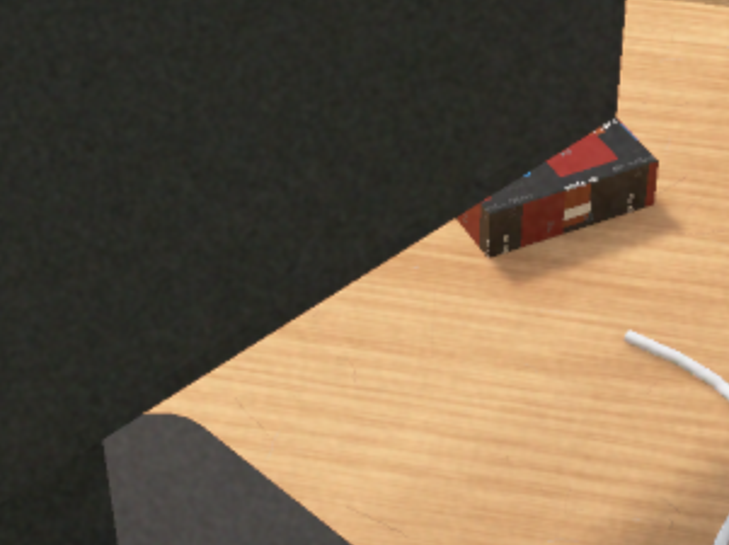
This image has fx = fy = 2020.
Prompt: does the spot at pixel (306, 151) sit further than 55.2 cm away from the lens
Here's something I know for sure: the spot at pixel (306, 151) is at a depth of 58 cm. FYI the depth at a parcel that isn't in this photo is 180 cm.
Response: yes

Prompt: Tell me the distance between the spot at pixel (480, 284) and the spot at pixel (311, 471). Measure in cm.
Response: 11.5

